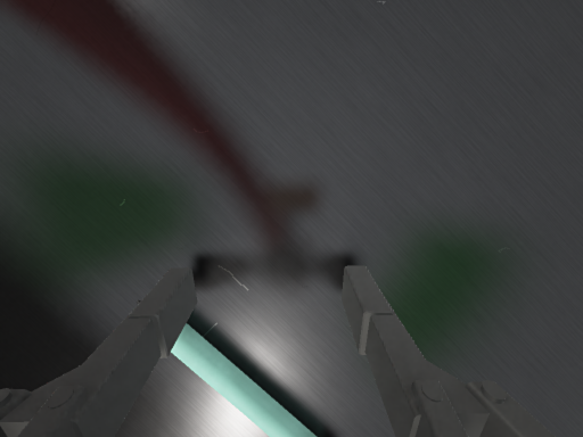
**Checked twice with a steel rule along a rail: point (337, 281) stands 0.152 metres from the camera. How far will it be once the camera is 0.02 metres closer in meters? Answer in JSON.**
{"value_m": 0.132}

